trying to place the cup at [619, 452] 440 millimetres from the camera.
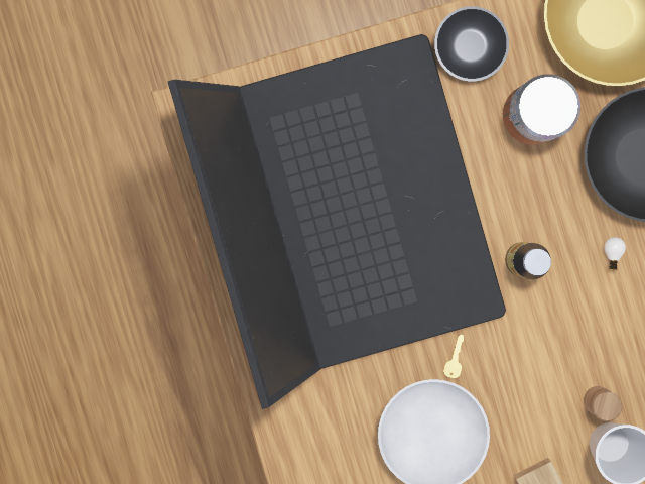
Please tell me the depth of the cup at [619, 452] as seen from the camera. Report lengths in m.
approximately 1.53 metres
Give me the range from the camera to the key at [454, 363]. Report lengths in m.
approximately 1.53 metres
